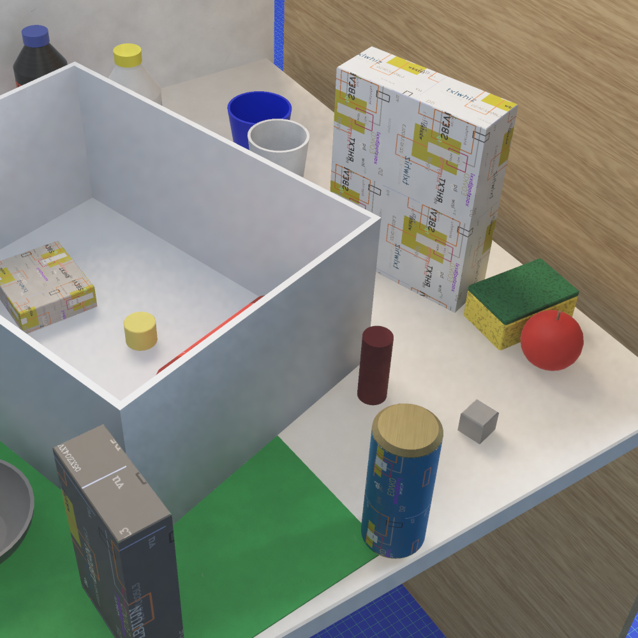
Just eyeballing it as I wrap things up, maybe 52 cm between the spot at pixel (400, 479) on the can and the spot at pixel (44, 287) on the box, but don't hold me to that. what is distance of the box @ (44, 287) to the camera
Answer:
Approx. 100.5 cm.
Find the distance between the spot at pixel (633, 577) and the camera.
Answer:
Approx. 121.3 cm.
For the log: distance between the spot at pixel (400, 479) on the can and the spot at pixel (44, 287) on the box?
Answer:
Approx. 44.5 cm.
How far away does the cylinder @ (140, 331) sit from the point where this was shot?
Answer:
Approx. 96.8 cm.
